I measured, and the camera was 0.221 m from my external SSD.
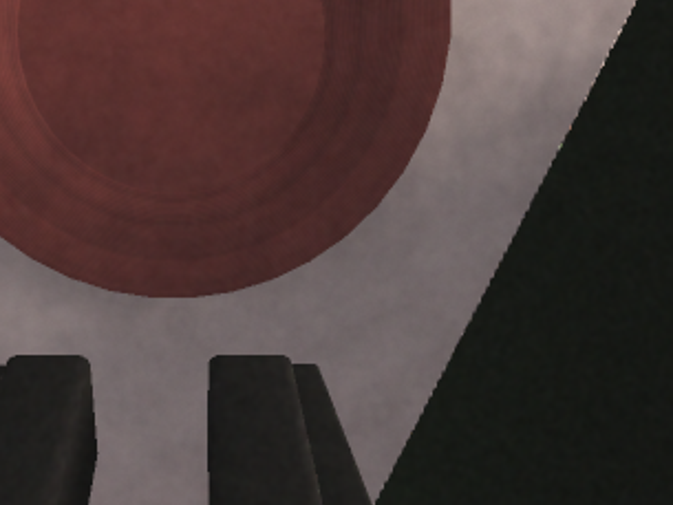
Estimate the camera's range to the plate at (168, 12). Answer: approx. 0.324 m
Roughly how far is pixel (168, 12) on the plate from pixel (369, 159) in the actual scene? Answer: approx. 0.119 m
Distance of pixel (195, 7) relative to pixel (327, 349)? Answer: approx. 0.206 m
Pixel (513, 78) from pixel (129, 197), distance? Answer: approx. 0.199 m
